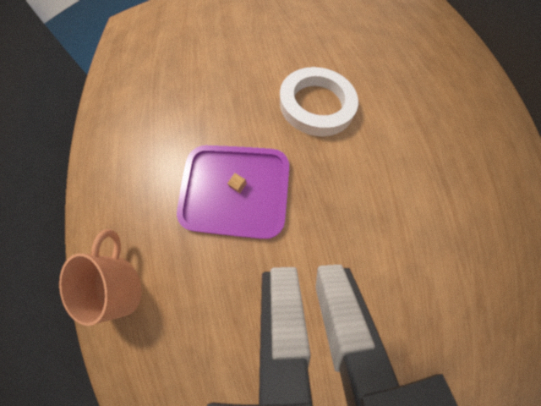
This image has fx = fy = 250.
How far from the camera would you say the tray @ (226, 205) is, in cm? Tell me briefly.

Looks like 31 cm.

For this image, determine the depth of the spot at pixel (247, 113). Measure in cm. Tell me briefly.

34.7 cm from the camera.

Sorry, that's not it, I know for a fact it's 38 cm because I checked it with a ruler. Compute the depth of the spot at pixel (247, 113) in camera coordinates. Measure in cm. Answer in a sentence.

That's 38 cm.

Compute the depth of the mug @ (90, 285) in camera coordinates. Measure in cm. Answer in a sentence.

The camera is 29.8 cm from the mug @ (90, 285).

